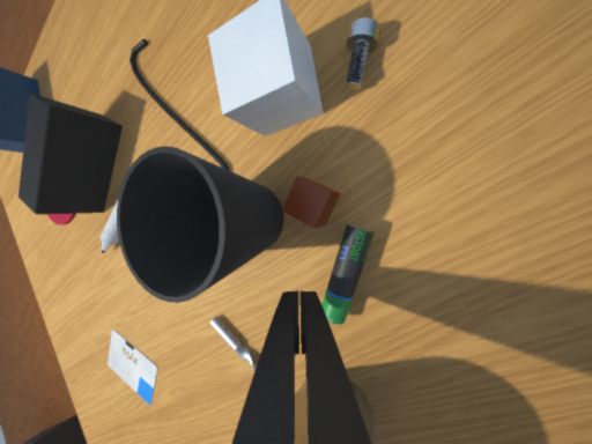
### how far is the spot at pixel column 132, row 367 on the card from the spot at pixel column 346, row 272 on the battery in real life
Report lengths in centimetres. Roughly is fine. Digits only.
30

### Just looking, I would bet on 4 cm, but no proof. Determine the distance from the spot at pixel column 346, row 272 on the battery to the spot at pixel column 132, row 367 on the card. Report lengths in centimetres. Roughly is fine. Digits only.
30

